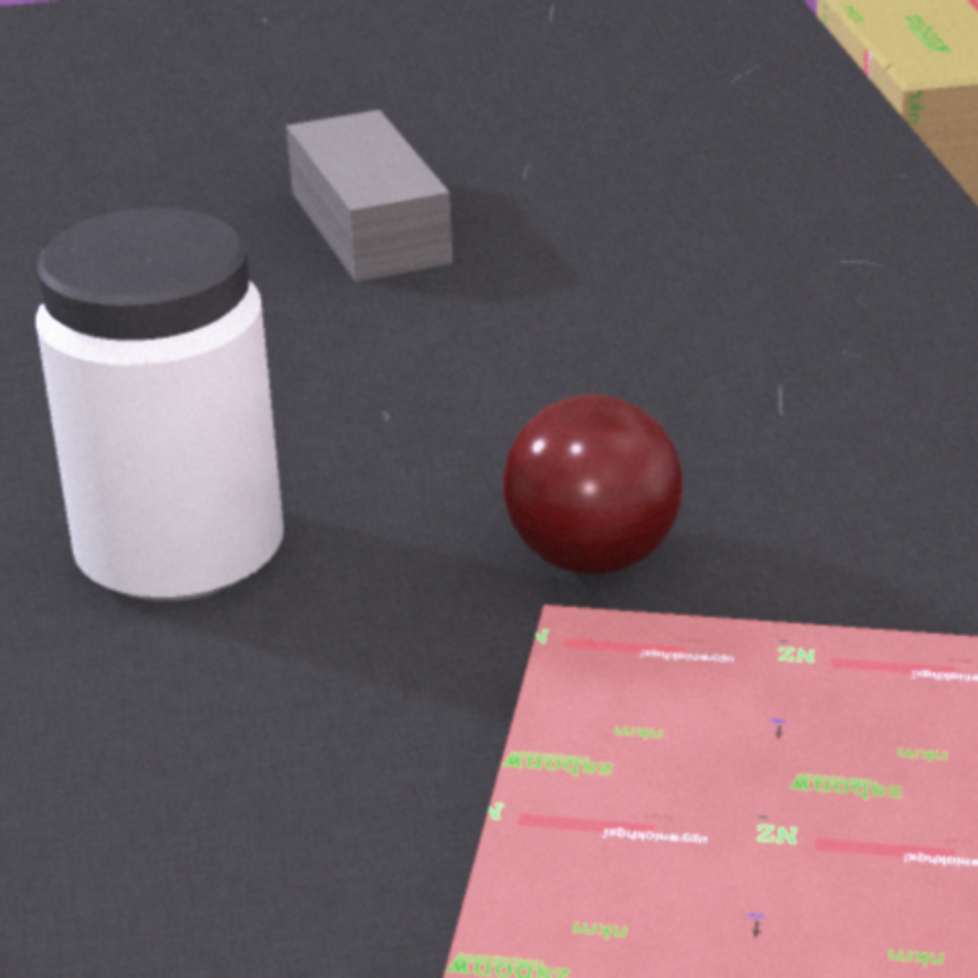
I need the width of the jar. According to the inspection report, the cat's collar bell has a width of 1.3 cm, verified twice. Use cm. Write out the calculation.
Depth ≈ 69.8 cm
Endpoints: (52, 418), (267, 391)
Span in pixels = √((267 - 52)² + (418 - 391)²) = 217 px
Focal length ≈ 2300 px
Actual span = depth · span in pixels / focal length = 69.8 · 217 / 2300 = 6.6 cm
